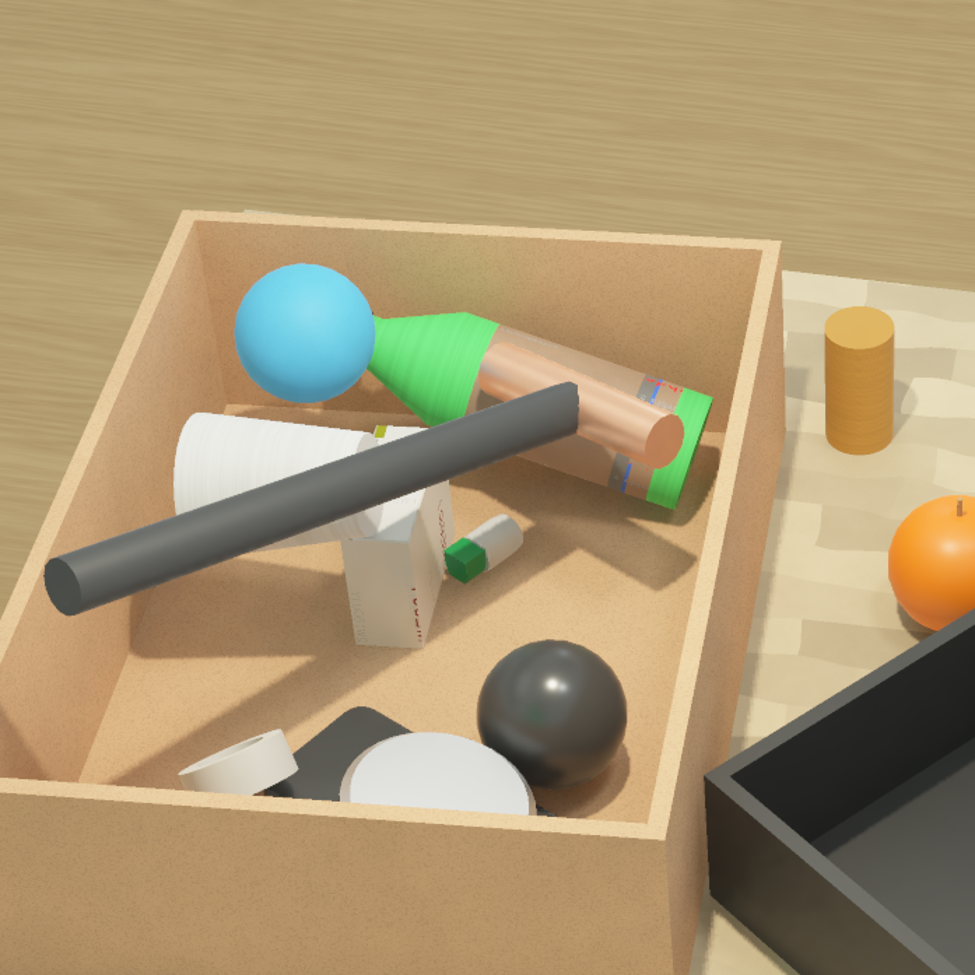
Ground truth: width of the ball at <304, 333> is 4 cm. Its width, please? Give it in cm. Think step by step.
Real span = 4.0 cm (your figure)
Answer: 4.0 cm
